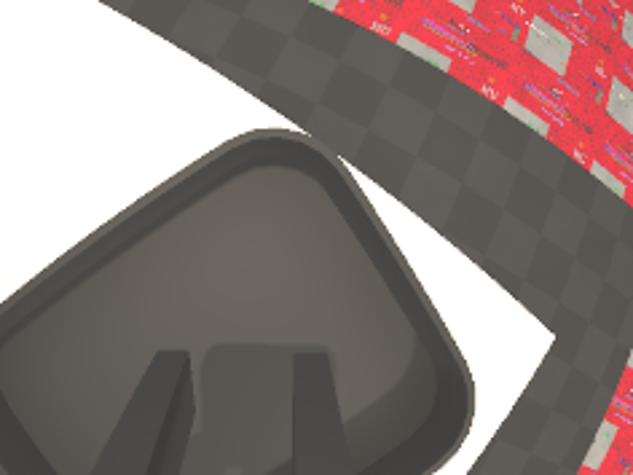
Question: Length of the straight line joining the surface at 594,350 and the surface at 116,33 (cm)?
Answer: Roughly 36.7cm

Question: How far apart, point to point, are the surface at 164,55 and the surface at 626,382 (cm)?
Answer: Roughly 122.4cm

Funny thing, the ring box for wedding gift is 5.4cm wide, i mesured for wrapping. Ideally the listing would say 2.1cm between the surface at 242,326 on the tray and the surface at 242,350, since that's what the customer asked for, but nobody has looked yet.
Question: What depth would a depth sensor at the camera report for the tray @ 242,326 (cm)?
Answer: Roughly 24.6cm

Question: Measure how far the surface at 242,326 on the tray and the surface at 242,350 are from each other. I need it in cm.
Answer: Roughly 1.3cm

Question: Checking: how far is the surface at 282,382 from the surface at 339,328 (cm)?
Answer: Roughly 4.2cm

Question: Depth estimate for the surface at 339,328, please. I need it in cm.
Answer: Roughly 25.4cm

